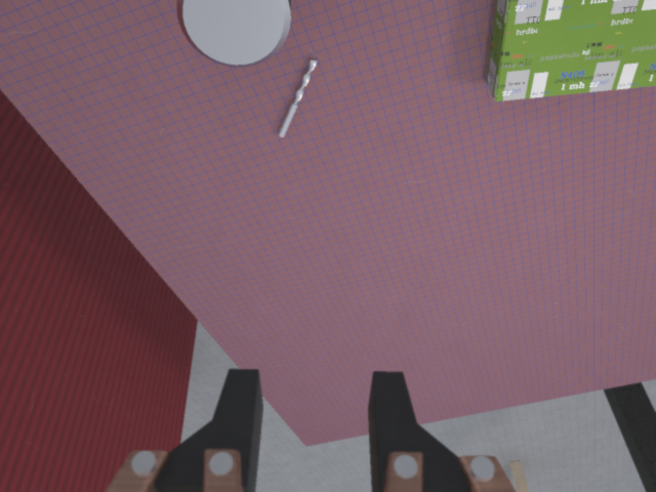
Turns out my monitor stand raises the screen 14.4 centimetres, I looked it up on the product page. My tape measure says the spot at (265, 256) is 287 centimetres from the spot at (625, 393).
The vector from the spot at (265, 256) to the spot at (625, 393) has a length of 287 centimetres.
